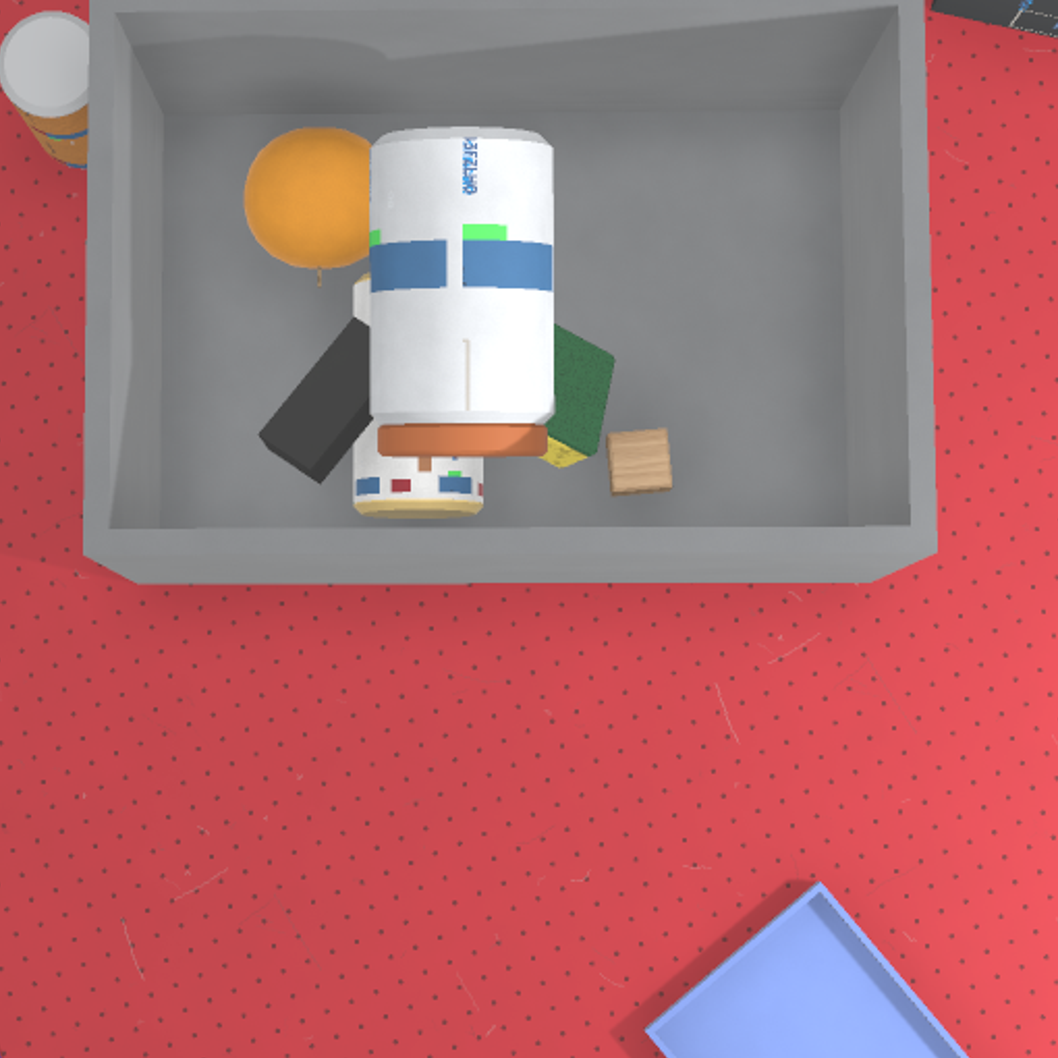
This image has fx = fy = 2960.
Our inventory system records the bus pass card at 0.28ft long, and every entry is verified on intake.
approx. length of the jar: 0.5ft.
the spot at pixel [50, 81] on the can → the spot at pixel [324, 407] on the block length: 0.7ft.
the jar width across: 0.3ft.
